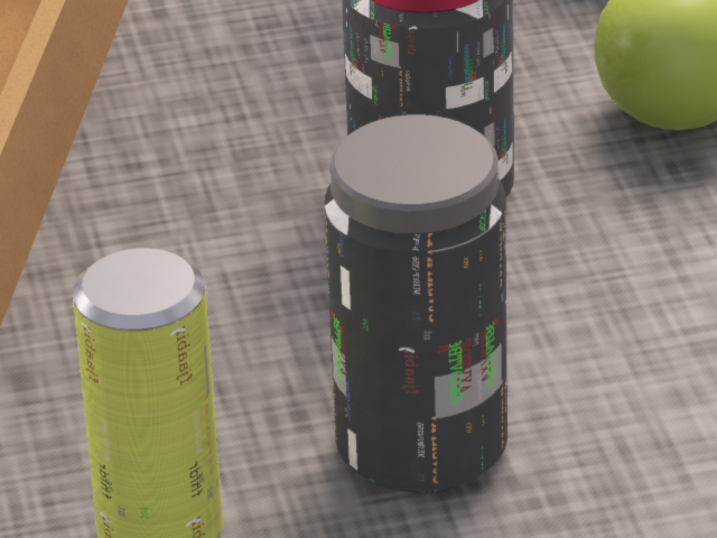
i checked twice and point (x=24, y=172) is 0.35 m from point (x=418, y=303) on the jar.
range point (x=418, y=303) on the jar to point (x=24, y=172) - 0.35 m
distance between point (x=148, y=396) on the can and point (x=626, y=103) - 0.49 m
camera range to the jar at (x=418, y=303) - 1.75 m
